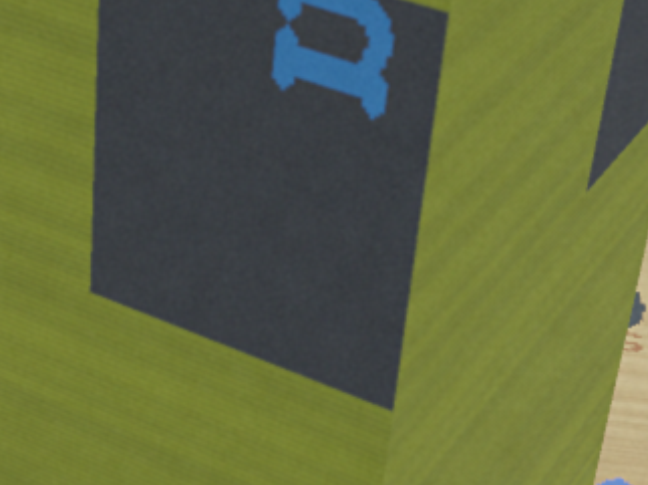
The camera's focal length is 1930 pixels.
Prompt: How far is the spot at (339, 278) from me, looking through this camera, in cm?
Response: 16.1 cm

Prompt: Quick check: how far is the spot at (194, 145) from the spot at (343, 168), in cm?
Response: 1.4 cm

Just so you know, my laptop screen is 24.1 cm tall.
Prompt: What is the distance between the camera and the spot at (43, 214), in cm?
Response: 17.3 cm

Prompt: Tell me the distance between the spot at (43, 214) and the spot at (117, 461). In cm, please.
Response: 2.6 cm

